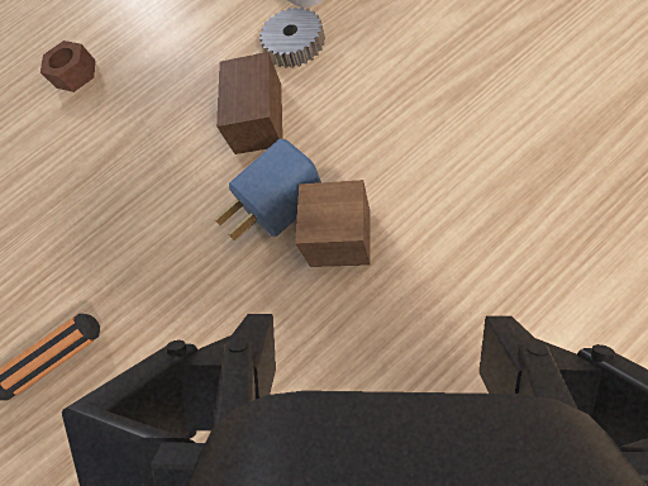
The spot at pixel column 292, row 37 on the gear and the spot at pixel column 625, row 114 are 20.7 centimeters apart.
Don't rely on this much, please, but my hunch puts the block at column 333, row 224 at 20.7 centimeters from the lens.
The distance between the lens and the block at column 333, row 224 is 22 centimeters.
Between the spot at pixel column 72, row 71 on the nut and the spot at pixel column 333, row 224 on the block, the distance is 25.1 centimeters.
